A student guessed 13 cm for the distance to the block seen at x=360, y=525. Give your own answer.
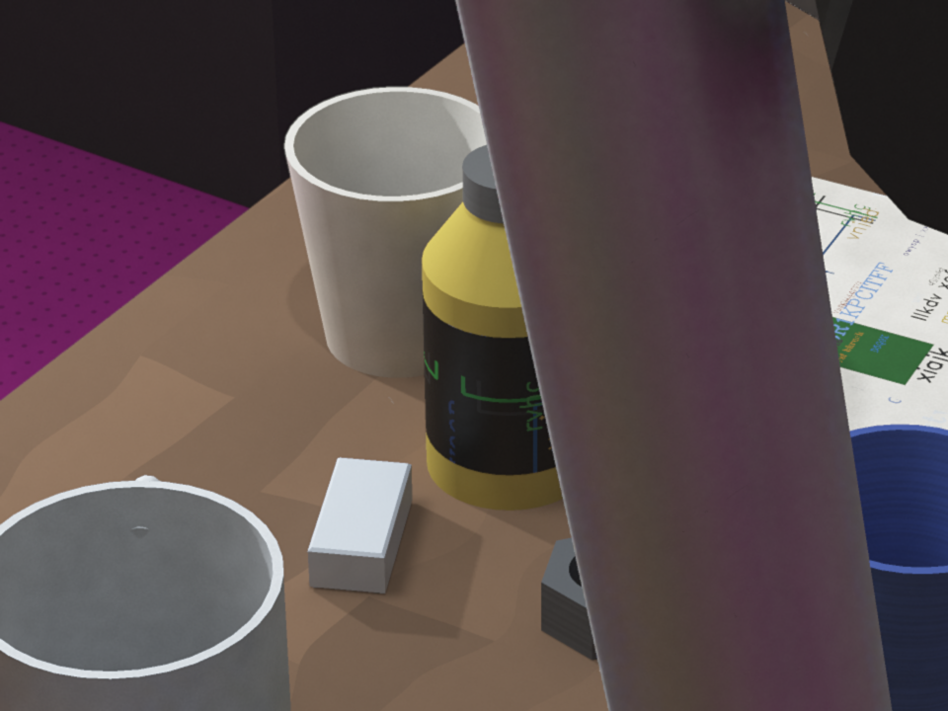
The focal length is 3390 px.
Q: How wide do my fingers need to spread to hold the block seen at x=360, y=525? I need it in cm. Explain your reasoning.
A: Distance: about 112.2 cm
Edges: (320, 514), (401, 537)
Size in the image = sqrt((401 - 320)^2 + (537 - 514)^2) = 84 px
Actual size = distance * size in the image / focal length = 112.2 * 84 / 3390 = 2.8 cm
